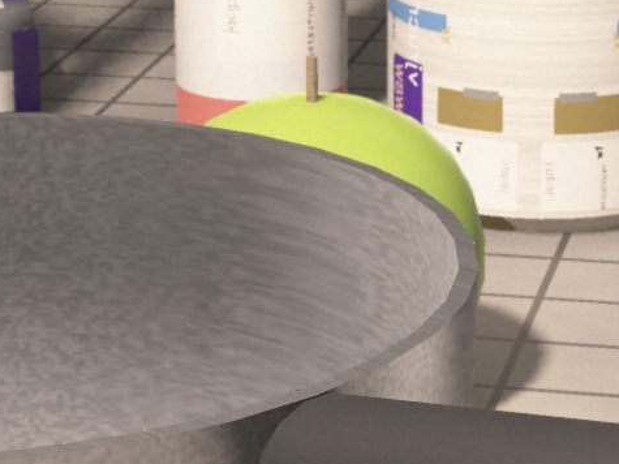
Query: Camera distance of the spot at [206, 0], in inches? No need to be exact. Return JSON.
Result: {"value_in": 32}
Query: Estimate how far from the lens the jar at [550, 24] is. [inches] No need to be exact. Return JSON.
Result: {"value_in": 29}
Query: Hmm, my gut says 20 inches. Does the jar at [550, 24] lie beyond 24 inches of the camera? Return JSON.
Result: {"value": true}
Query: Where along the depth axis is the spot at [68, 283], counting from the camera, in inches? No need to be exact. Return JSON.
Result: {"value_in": 20}
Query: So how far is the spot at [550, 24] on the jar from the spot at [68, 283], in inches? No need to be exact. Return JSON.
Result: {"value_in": 10}
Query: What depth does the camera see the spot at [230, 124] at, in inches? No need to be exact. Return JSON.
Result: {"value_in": 24}
